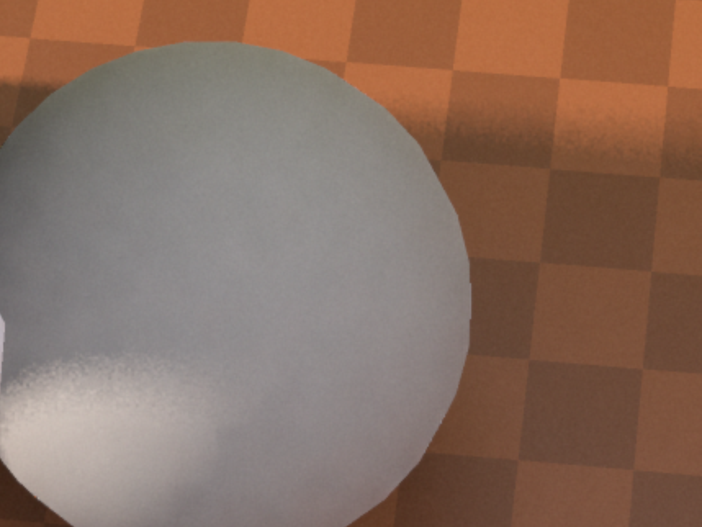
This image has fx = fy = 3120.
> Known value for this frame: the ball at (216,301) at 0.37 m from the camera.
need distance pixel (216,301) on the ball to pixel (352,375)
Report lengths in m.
It comes to 0.02 m.
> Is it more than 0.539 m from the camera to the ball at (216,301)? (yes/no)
no
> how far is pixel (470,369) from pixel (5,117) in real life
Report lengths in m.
It comes to 0.081 m.
